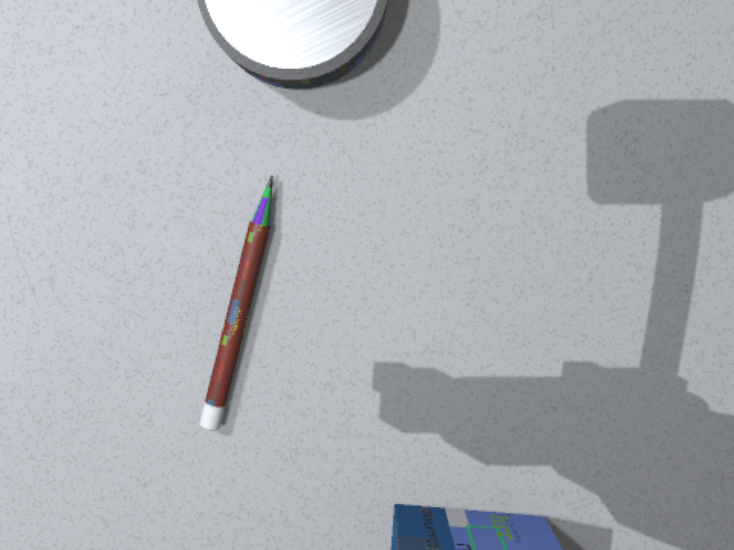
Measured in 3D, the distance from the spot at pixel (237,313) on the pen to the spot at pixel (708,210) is 24 cm.
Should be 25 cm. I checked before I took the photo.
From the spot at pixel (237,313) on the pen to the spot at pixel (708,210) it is 25 cm.
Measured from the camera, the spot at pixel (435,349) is 34 cm away.
